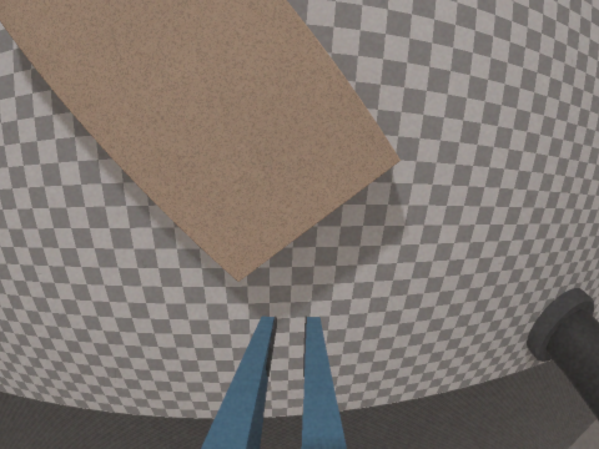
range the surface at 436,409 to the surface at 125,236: 195.3cm.
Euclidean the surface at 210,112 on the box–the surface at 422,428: 213.9cm.
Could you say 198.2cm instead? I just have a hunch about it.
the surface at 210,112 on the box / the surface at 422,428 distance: 213.9cm.
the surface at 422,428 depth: 168.8cm.
